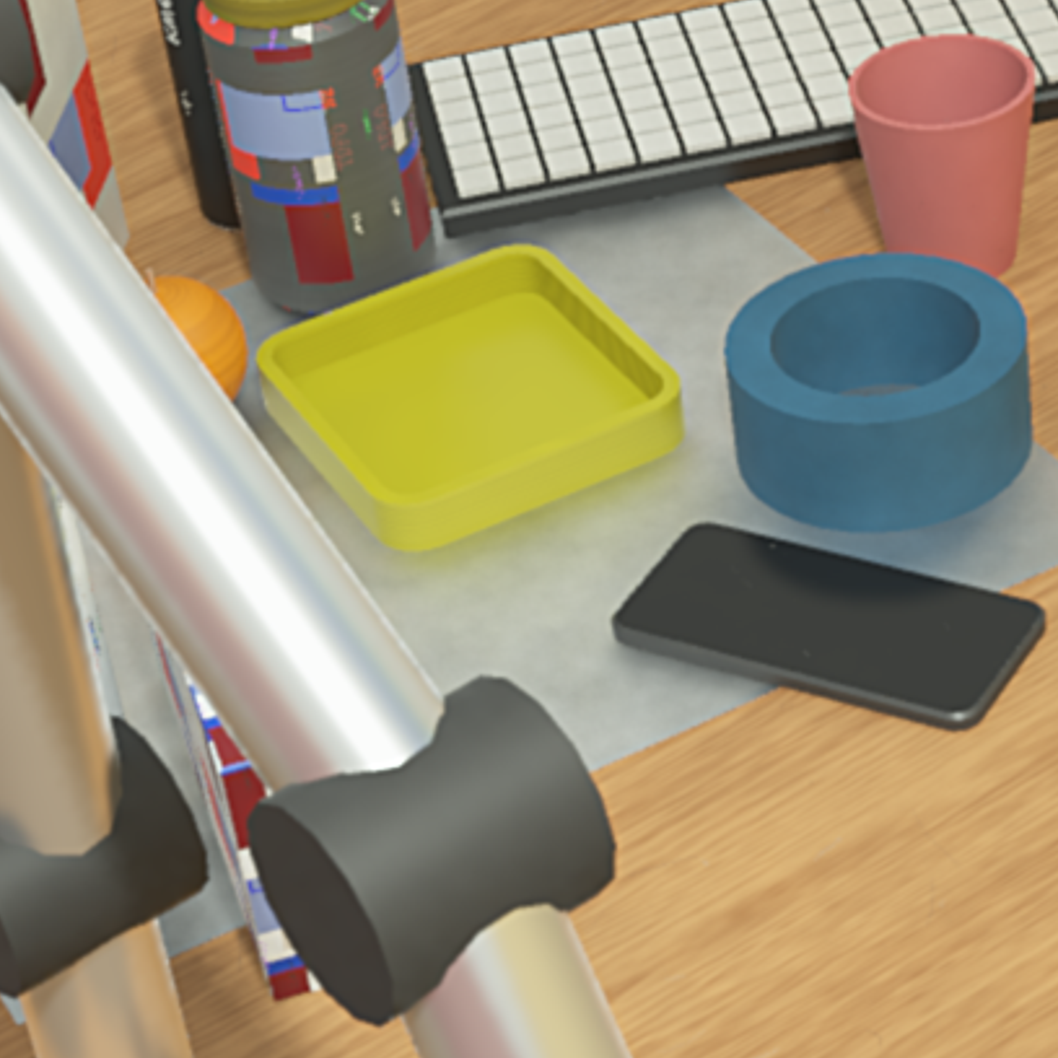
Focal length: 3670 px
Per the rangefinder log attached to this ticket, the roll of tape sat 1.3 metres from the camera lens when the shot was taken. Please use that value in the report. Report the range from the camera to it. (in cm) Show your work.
Distance = 130.0 cm (as stated)
Answer: 130.0 cm
